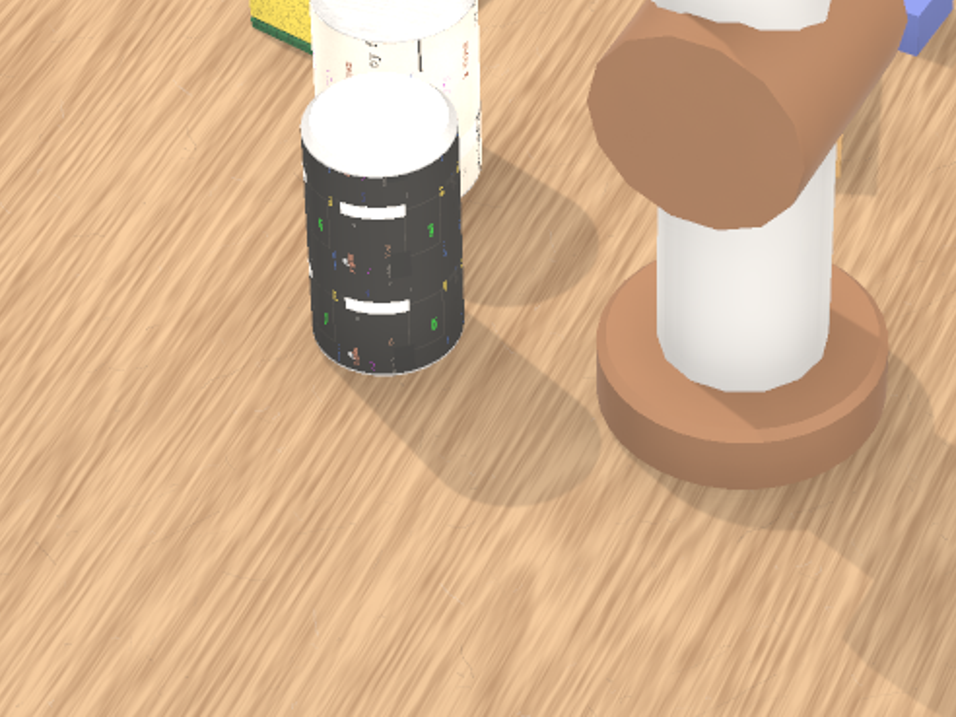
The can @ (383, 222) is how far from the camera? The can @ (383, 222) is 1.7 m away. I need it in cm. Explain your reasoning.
Depth = 170.0 cm (as stated)
So the depth is 170.0 cm.
